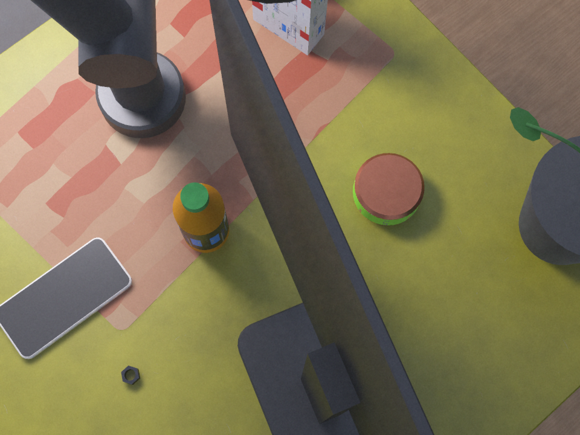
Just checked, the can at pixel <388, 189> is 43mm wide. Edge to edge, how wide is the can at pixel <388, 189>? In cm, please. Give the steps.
Real size ≈ 4.3 cm (your figure)
So the width is 4.3 cm.
